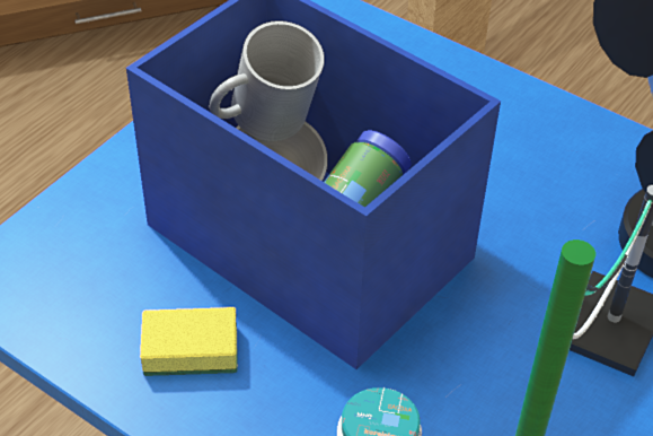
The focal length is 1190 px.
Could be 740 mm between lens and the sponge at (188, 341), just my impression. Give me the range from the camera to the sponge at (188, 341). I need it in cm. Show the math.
Real size ≈ 9.3 cm
Endpoints: (141, 343), (235, 340)
Apparent size = √((235 - 141)² + (343 - 340)²) = 94 px
Depth = focal length · real size / apparent size = 1190 · 9.3 / 94 = 117.7 cm
